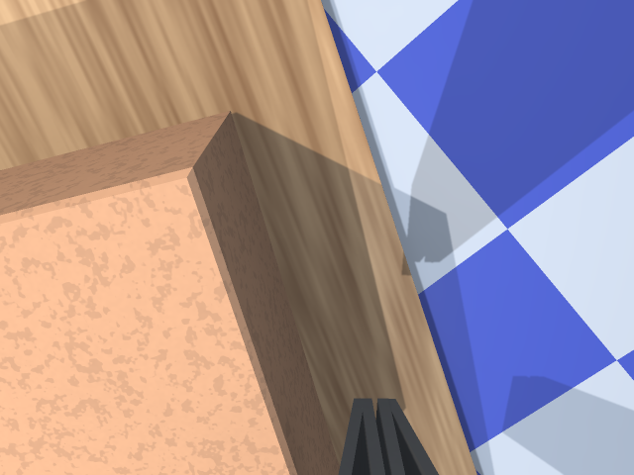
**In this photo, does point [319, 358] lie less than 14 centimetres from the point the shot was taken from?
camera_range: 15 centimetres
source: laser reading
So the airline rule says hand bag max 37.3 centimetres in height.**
Nope.

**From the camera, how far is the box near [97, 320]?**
9.7 centimetres.

